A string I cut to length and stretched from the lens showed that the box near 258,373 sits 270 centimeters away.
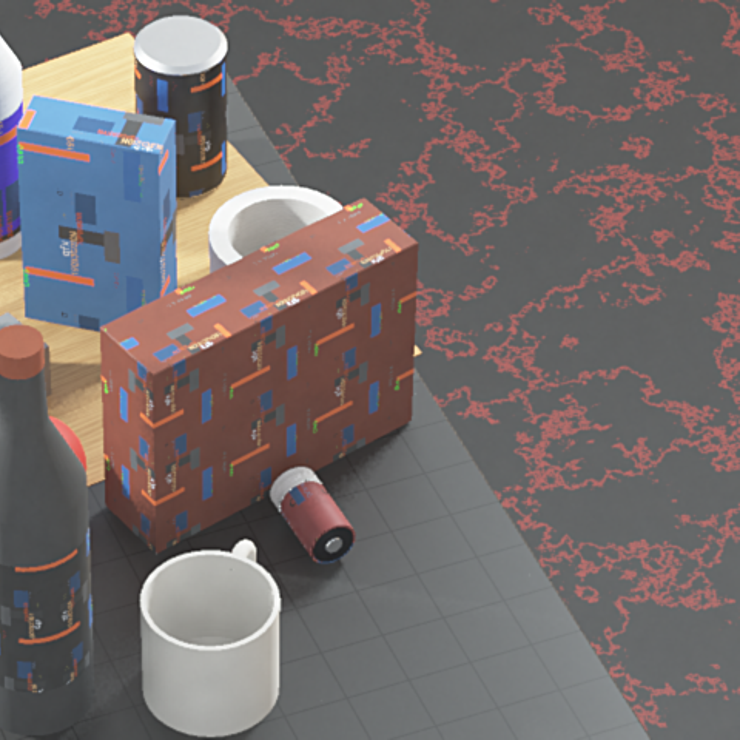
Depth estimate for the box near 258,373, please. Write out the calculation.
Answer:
Distance from the camera ≈ 270.0 cm (from the question)
No estimate is needed, so the answer is 270.0 cm.
